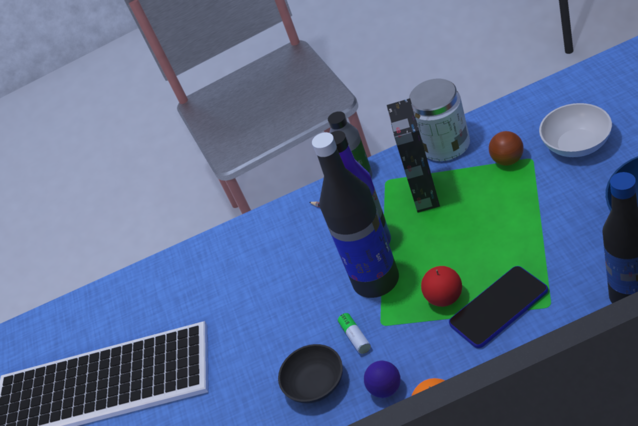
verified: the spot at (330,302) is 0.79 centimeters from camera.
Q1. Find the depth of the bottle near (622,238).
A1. 117.8 centimeters.

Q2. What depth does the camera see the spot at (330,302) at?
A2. It looks closer to 144.2 centimeters, so I'd double-check that 0.79 centimeters.

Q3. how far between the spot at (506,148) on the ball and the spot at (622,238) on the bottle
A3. 35.4 centimeters.

